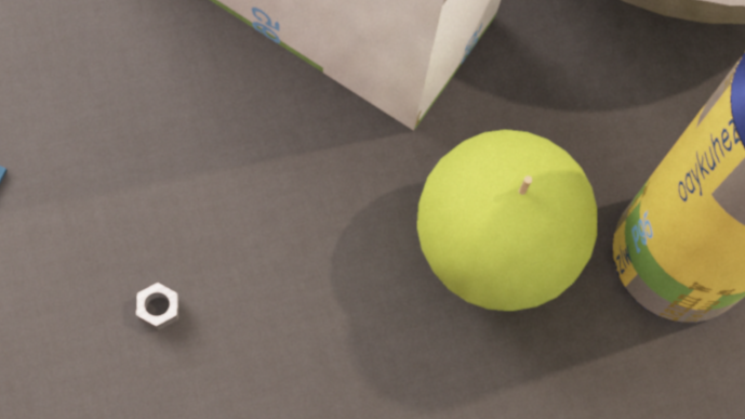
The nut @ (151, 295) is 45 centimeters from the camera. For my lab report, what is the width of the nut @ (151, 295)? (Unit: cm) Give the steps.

Distance = 45.0 cm (your figure)
Endpoints: (137, 306), (177, 306)
Span in the image = 177 - 137 = 40 px
Focal length ~ 1190 px
Actual span = distance * span in the image / focal length = 45.0 * 40 / 1190 = 1.5 cm
